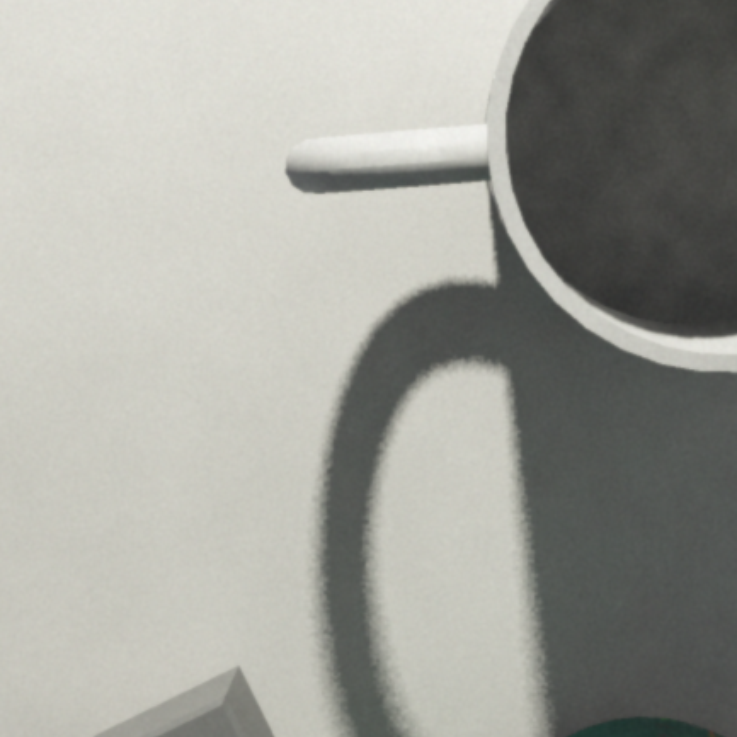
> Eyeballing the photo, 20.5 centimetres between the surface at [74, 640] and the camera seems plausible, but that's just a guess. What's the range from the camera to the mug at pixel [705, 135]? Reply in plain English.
Somewhere near 65.2 centimetres.
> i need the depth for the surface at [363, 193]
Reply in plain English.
Somewhere near 65.9 centimetres.
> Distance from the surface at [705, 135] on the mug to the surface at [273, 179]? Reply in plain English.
That's roughly 8.7 centimetres.
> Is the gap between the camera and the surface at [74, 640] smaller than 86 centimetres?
yes
